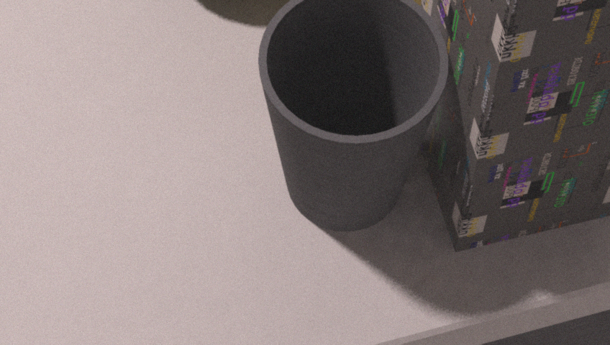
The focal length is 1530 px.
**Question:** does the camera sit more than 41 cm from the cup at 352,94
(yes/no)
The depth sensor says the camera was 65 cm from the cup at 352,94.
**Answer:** Yes

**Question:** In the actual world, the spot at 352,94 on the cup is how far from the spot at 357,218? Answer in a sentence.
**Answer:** I get 5 cm.

